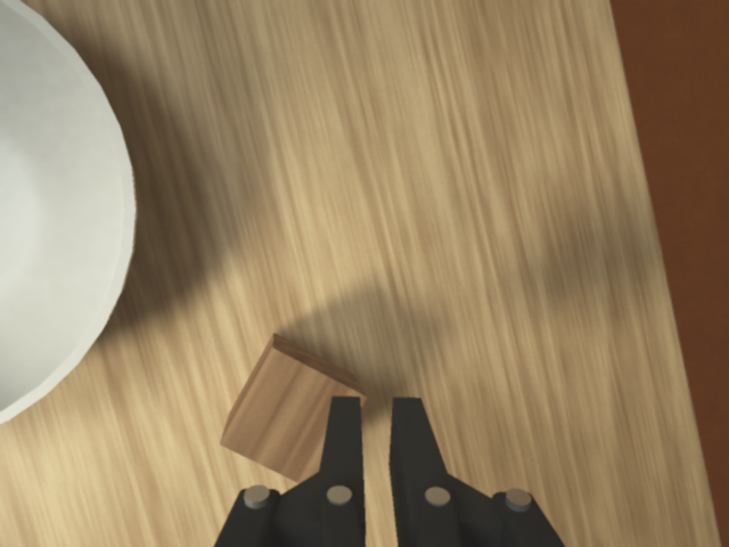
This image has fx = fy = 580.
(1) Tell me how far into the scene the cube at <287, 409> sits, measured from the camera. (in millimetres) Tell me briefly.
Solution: Roughly 173mm from the viewpoint.
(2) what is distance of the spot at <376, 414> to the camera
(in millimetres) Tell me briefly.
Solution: Estimated at 210mm.
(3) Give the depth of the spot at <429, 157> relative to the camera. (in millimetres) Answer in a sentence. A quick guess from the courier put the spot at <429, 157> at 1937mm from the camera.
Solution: The camera is 209mm from the spot at <429, 157>.
